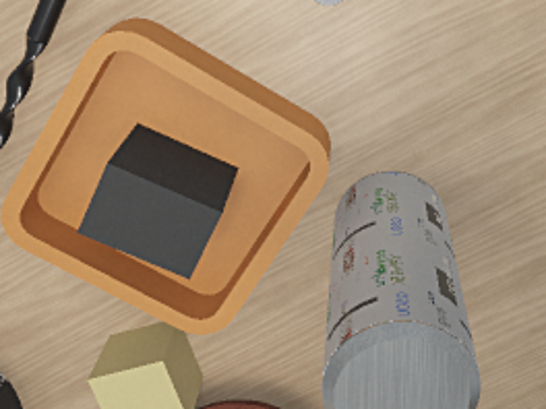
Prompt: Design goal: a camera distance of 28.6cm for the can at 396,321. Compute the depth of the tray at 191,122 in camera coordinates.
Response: 39cm

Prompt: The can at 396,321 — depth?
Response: 27.6cm

